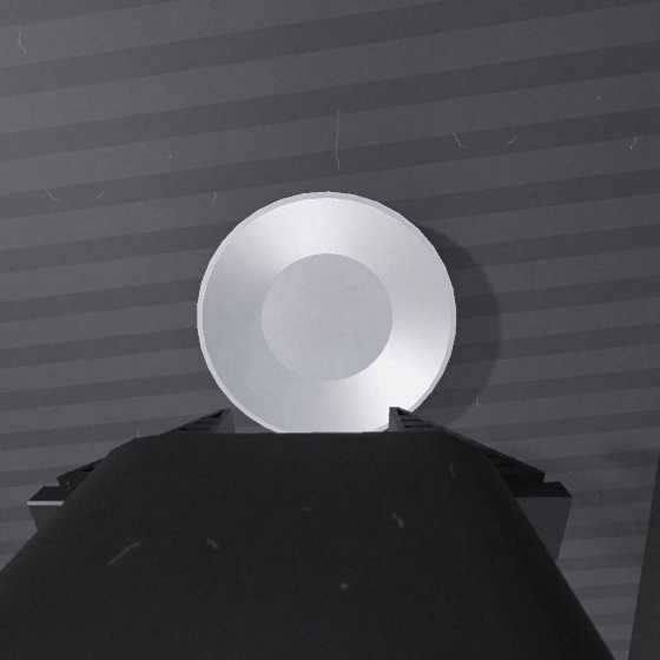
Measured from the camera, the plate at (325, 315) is 22.2 centimetres away.
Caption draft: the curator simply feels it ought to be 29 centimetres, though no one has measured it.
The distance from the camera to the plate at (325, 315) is 22.2 centimetres.
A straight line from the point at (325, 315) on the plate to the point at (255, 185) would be 8.5 centimetres long.
